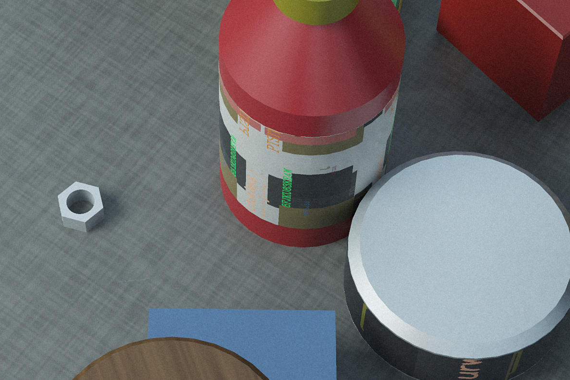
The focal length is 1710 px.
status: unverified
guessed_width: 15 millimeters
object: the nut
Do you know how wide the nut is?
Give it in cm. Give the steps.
Distance from the camera ≈ 65.5 cm
Endpoints: (61, 211), (102, 202)
Size in the image = √((102 − 61)² + (211 − 202)²) = 42 px
True size = distance from the camera × size in the image / focal length = 65.5 × 42 / 1710 = 1.6 cm
